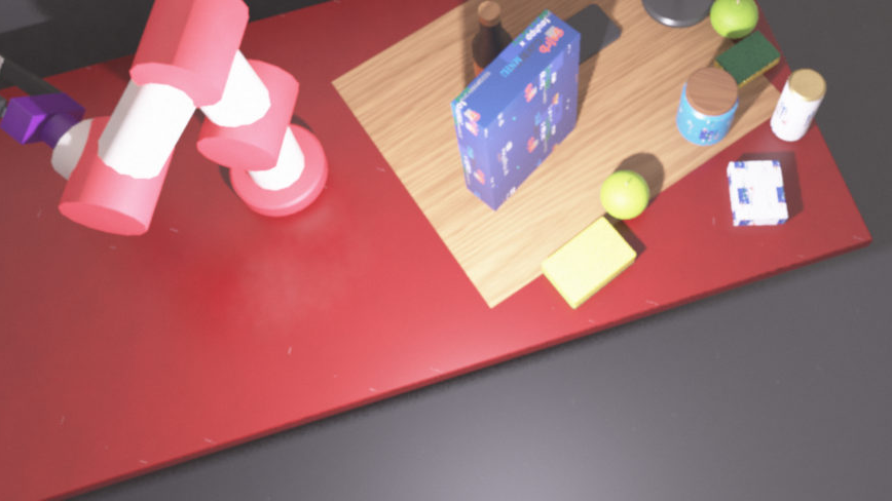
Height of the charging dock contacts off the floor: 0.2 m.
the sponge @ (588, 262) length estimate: 0.11 m
